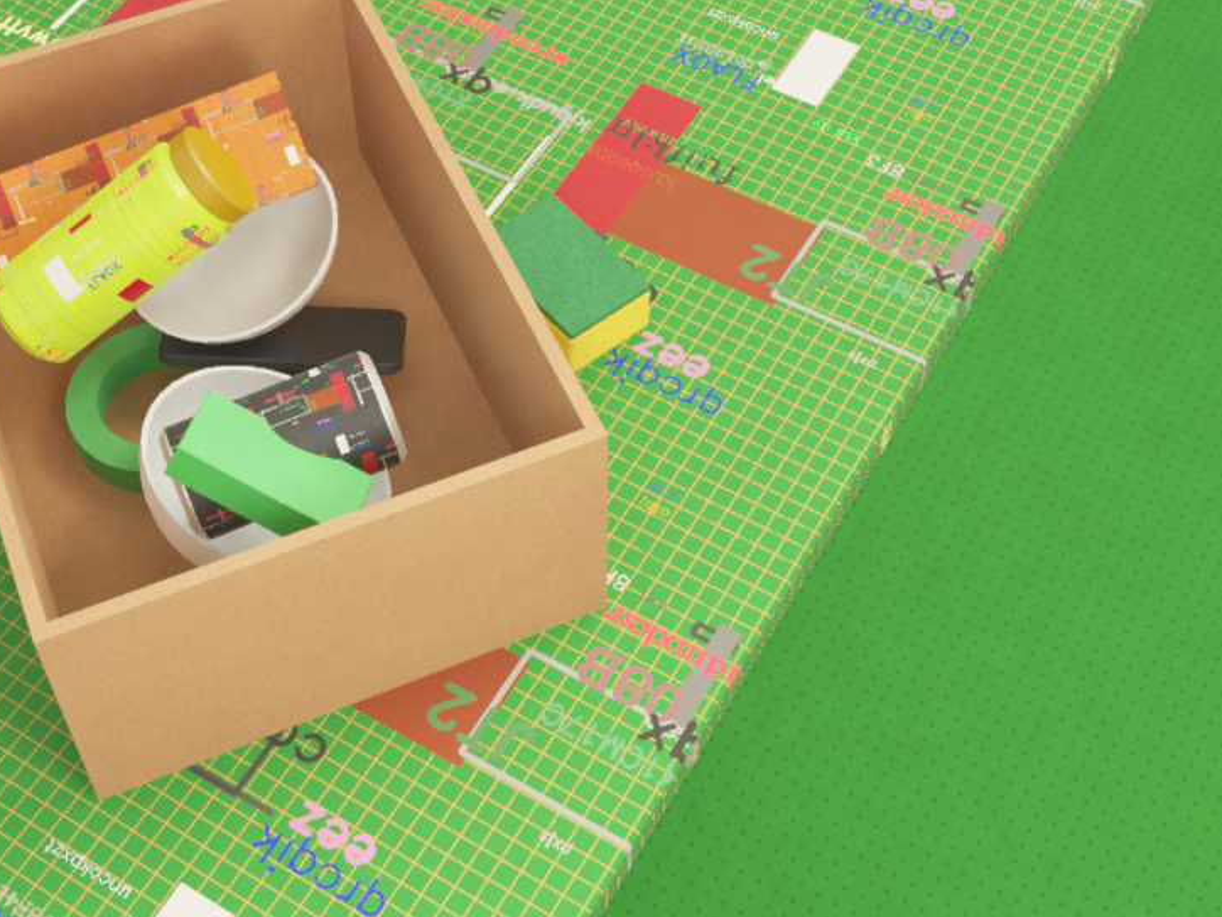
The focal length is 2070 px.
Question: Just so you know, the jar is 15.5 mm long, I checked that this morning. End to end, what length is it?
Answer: I think there's been a mix-up: it looks like 15.5 cm, not 15.5 mm.

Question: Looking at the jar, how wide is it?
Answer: 6 cm

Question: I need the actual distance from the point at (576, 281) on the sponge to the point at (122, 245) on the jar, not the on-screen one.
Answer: 30.6 cm

